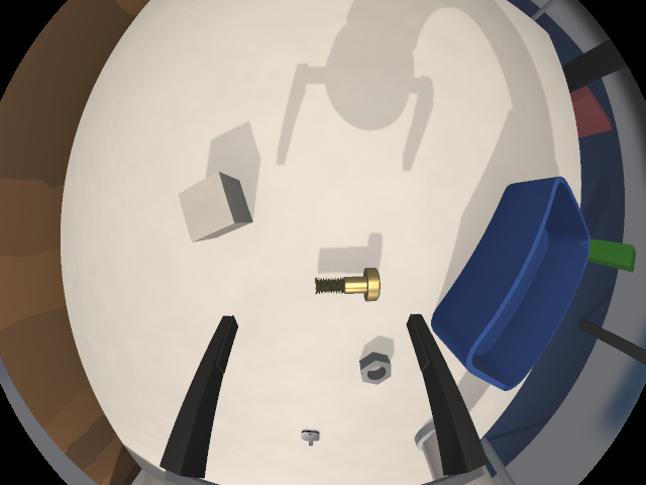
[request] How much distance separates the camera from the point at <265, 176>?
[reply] about 19.9 centimetres
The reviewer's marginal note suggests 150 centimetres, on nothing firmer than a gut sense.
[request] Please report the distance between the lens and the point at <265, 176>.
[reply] about 19.9 centimetres
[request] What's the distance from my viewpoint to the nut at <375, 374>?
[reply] about 21.1 centimetres
